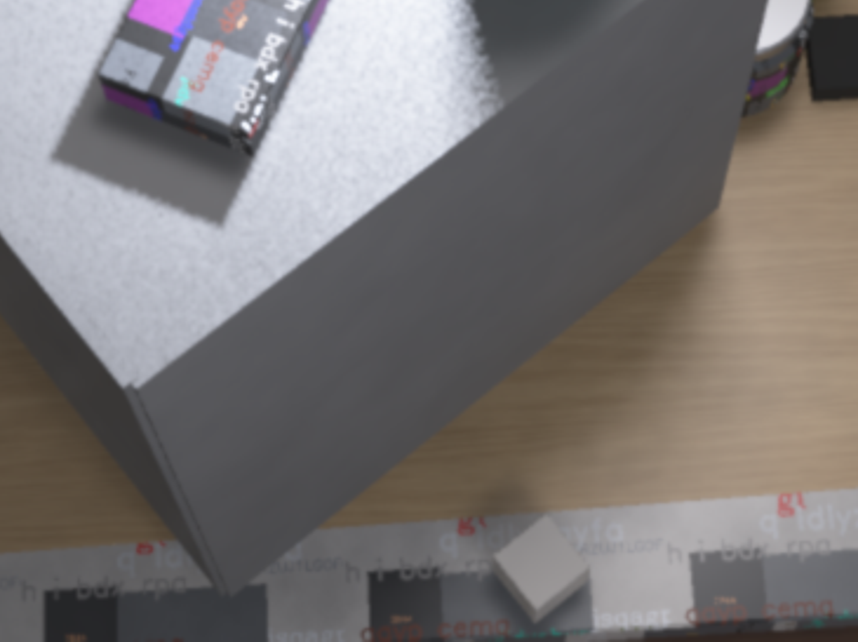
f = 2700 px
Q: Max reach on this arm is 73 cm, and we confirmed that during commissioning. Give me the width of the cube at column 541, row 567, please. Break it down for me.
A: Distance from the camera: about 143.5 cm
Opposite edges: (510, 592), (571, 543)
Size in the image = sqrt((571 - 510)^2 + (592 - 543)^2) = 78 px
Real size = distance from the camera * size in the image / focal length = 143.5 * 78 / 2700 = 4.1 cm
